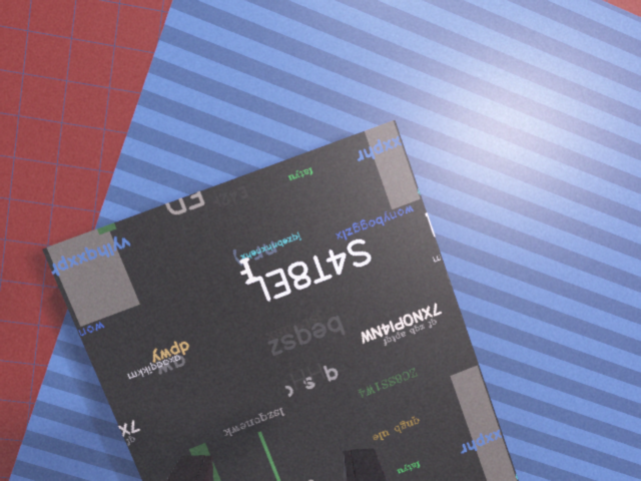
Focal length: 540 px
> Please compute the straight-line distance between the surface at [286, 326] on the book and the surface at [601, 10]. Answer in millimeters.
194 millimetres
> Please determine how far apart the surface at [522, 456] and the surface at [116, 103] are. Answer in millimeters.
241 millimetres
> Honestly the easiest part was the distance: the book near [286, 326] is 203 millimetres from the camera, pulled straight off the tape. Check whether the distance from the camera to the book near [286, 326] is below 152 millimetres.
nope
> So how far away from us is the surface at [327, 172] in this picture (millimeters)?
199 millimetres
